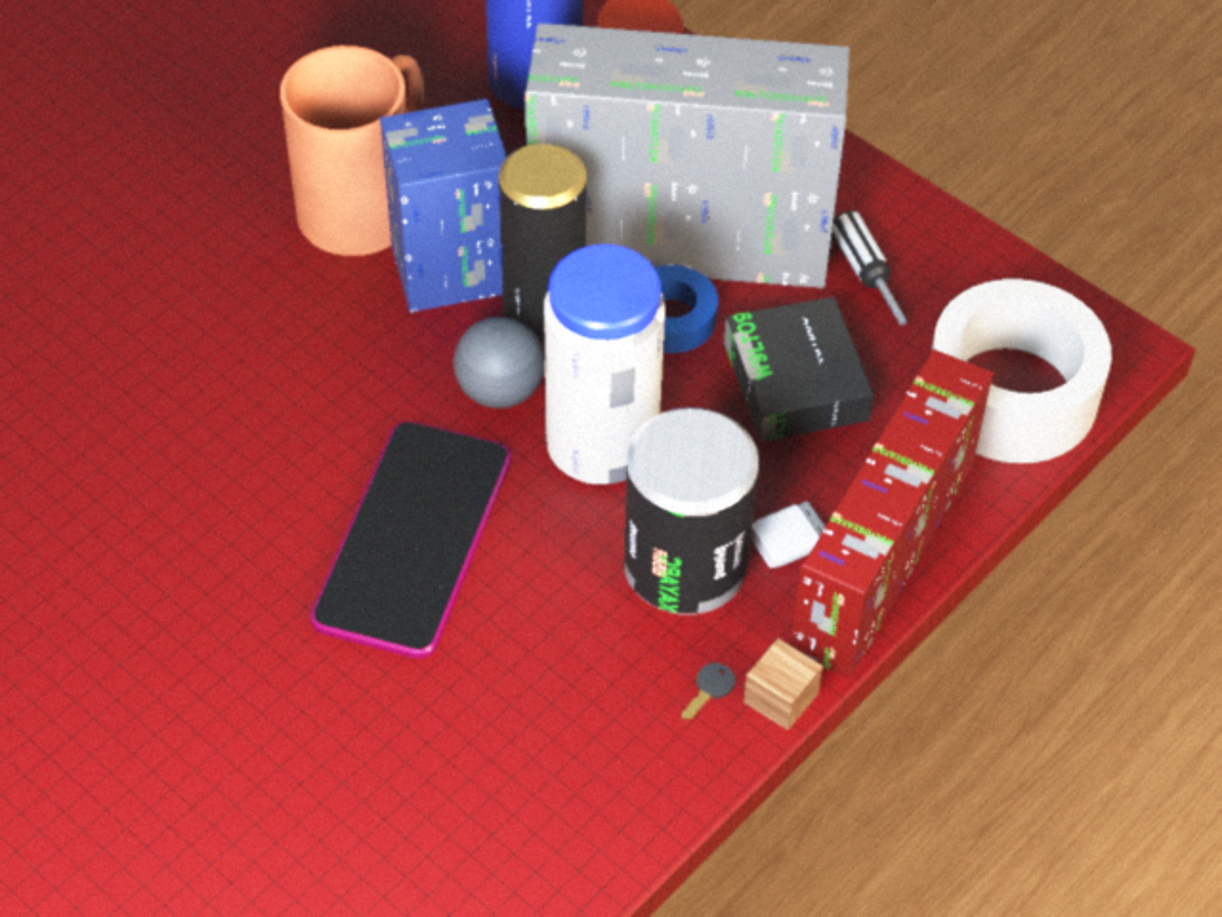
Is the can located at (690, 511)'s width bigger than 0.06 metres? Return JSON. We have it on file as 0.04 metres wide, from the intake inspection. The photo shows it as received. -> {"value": false}
